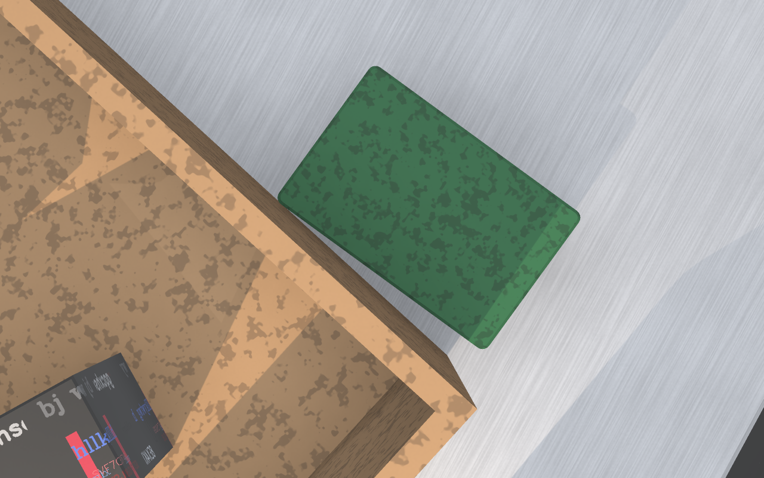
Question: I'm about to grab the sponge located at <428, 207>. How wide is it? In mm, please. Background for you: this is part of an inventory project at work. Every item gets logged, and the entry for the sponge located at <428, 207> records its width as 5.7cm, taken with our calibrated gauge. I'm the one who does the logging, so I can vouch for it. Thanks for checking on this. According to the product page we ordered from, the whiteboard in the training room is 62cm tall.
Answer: 57mm

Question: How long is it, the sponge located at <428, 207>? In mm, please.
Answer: 88mm

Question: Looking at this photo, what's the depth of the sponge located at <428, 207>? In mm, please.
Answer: 541mm

